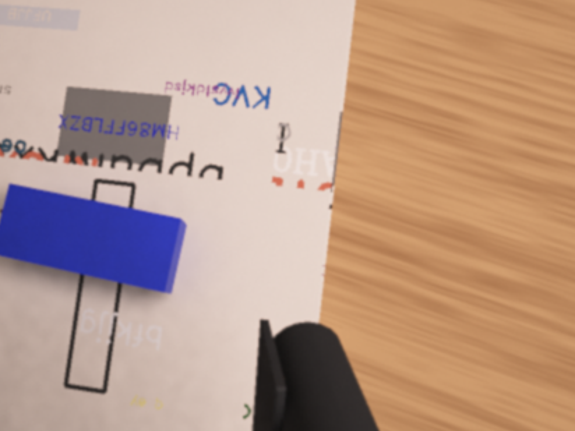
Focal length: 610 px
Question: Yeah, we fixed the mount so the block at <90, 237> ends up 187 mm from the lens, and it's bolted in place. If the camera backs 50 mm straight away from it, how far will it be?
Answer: 237 mm

